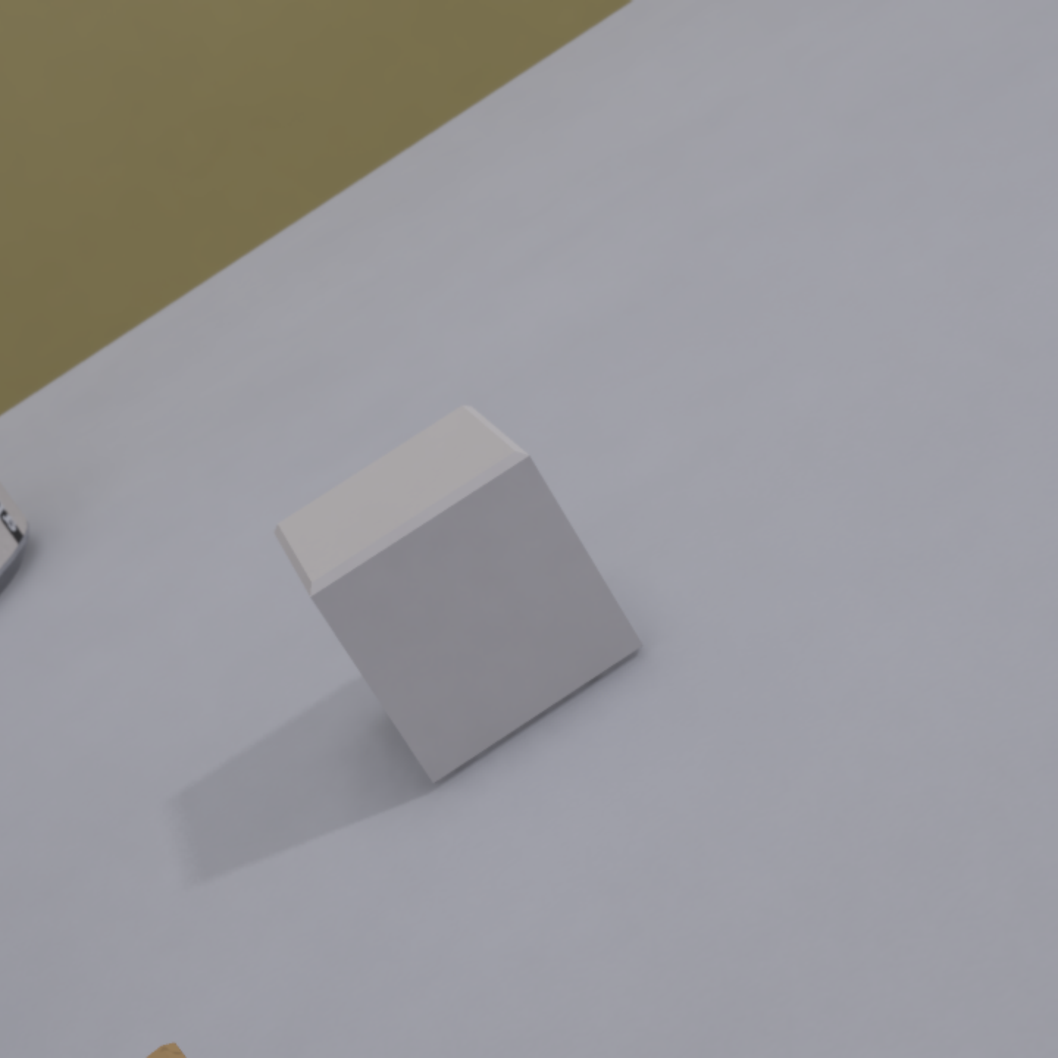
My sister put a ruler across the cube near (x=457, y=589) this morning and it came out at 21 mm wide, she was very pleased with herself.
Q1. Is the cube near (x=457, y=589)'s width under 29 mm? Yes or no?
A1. yes

